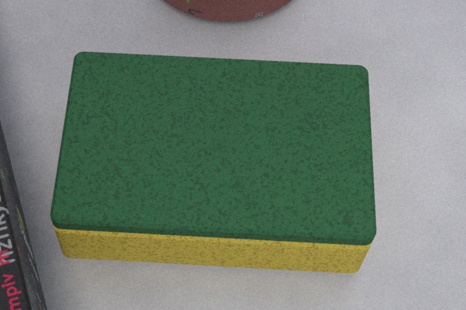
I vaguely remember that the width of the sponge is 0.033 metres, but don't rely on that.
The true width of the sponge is 0.066 metres.
